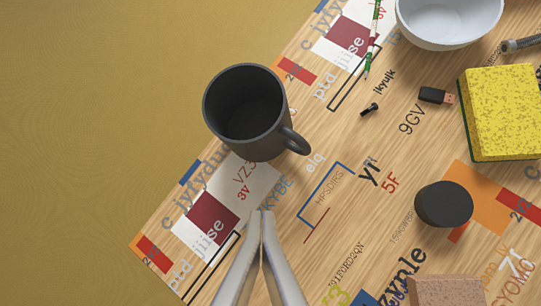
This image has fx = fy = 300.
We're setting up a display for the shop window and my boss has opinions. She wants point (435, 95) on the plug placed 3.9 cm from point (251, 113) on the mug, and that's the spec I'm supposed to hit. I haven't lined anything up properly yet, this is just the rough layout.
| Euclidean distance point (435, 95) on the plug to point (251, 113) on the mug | 22.8 cm. |
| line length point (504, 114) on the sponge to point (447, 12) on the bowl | 15.6 cm. |
